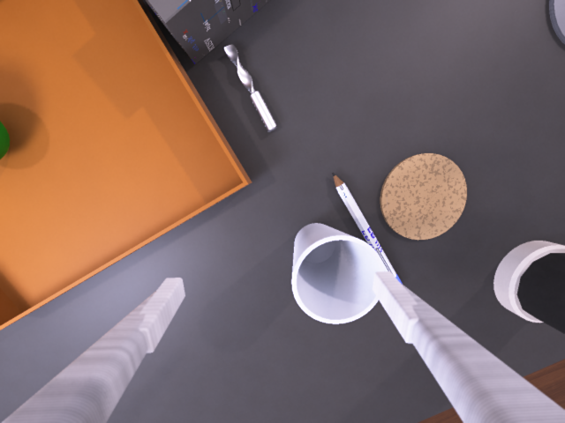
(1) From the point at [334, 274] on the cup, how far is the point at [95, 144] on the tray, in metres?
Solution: 0.26 metres
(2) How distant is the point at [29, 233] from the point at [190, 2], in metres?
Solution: 0.263 metres
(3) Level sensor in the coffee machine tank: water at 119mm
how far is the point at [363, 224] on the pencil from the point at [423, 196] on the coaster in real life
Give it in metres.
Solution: 0.071 metres
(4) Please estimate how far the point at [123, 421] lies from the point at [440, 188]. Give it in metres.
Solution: 0.451 metres
